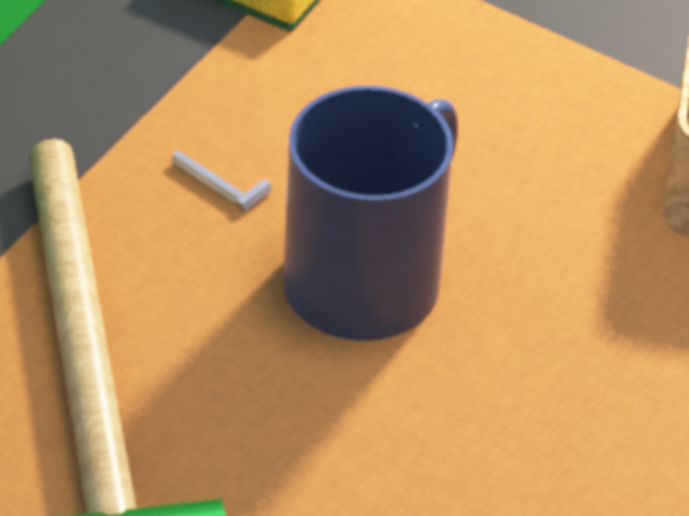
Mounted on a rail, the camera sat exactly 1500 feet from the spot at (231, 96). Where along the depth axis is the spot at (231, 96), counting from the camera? 1500 feet can't be right. It looks like about 6 feet.
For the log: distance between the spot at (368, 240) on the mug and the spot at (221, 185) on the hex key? Straight line: 0.5 feet.
